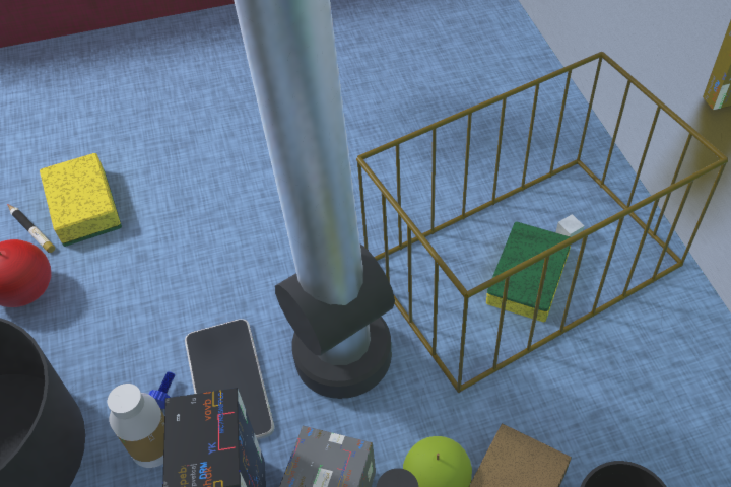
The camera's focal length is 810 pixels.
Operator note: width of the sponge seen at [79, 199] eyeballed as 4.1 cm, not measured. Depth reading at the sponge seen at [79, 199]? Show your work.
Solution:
Real size ≈ 7.2 cm
Edges: (49, 208), (109, 190)
Size in pixels = √((109 − 49)² + (208 − 190)²) = 63 px
Depth = focal length × real size ÷ size in pixels = 810 × 7.2 ÷ 63 = 92.6 cm
